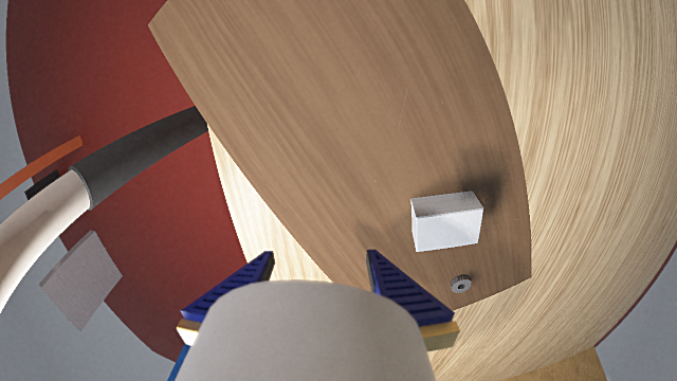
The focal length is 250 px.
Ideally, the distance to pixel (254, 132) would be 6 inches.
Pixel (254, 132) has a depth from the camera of 8.2 inches.
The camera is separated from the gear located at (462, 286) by 10.7 inches.
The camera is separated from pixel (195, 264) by 55.7 inches.
